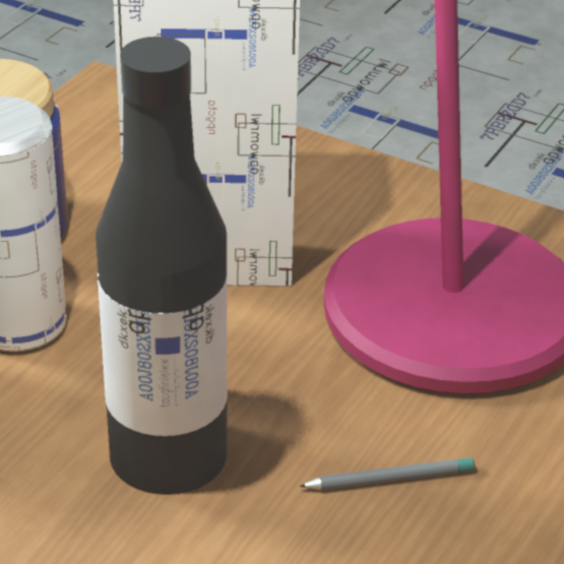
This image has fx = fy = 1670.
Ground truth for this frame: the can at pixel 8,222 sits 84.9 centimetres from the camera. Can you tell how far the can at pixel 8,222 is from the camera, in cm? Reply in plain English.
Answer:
That's given as 84.9 centimetres.
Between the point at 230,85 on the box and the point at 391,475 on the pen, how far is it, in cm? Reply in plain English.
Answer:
22 centimetres
